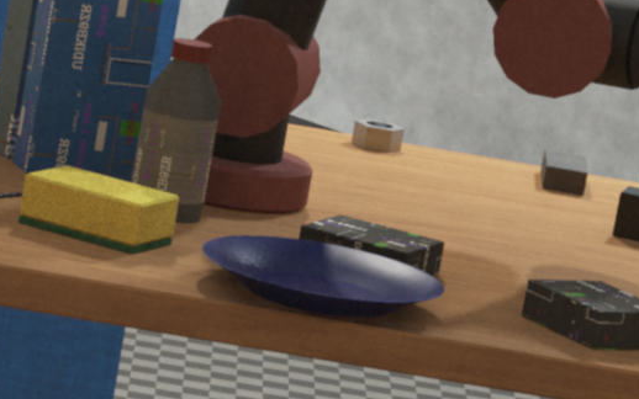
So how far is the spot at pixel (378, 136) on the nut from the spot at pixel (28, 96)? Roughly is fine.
0.5 m
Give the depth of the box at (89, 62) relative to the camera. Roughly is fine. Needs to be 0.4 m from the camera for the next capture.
3 m
